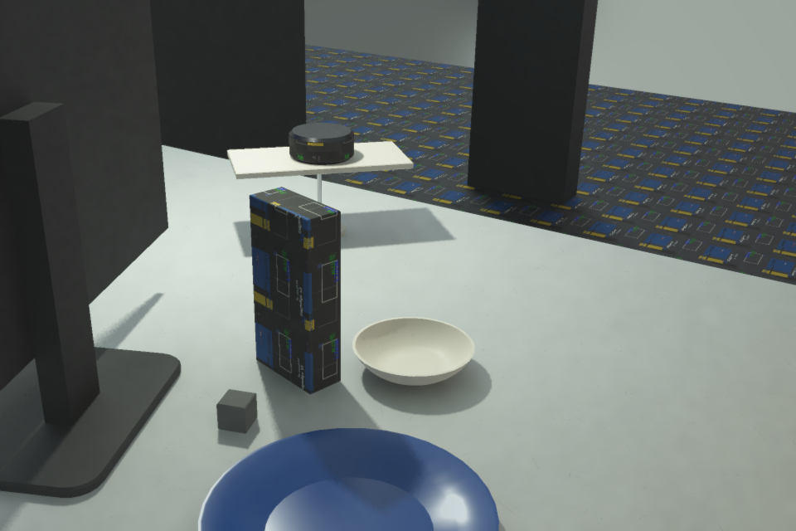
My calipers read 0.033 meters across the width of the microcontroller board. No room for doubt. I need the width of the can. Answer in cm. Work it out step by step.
Depth ≈ 115.6 cm
Edges: (289, 143), (353, 143)
Span in the image = 353 - 289 = 64 px
Focal length ≈ 900 px
Real span = depth · span in the image / focal length = 115.6 · 64 / 900 = 8.2 cm
